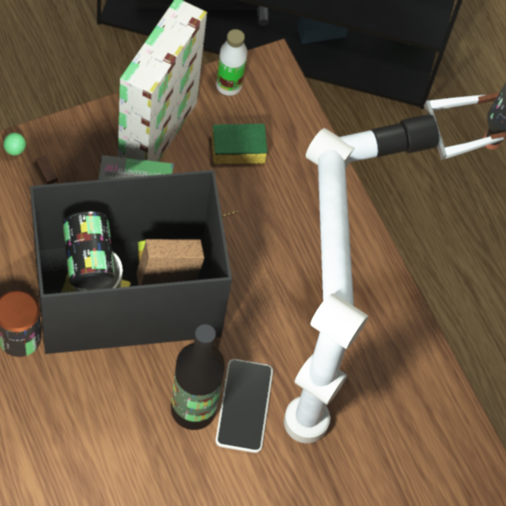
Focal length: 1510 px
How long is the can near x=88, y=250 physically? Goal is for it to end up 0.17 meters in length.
0.12 meters.

